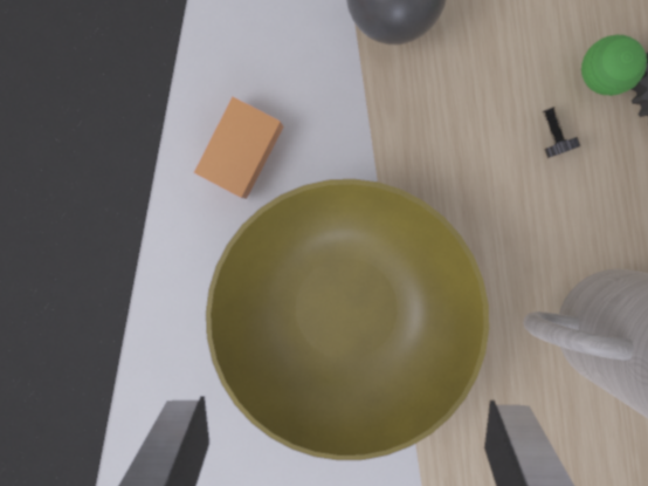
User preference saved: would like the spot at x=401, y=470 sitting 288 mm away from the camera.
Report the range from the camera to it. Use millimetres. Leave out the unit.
356
